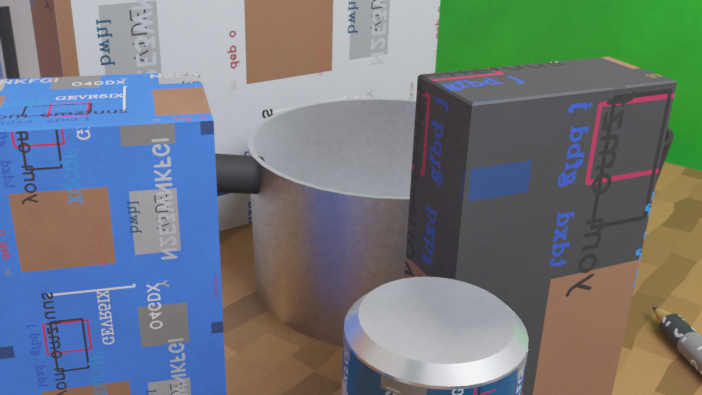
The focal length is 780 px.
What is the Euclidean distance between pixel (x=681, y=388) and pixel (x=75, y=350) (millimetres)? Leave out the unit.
305
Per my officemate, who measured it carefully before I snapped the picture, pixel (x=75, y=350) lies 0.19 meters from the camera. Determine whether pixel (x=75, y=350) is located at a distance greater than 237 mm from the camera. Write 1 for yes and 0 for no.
0
